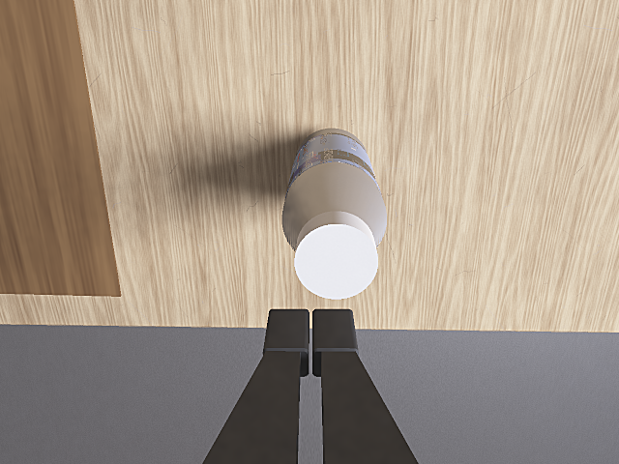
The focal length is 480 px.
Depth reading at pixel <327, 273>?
The distance between the lens and pixel <327, 273> is 17.4 centimetres.
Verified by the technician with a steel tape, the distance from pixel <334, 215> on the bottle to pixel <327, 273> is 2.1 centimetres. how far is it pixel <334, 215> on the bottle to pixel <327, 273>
Taking depth into account, pixel <334, 215> on the bottle and pixel <327, 273> are 2.1 centimetres apart.
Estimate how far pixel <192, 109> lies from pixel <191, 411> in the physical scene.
The Euclidean distance from pixel <191, 411> to pixel <192, 109> measures 113.7 centimetres.
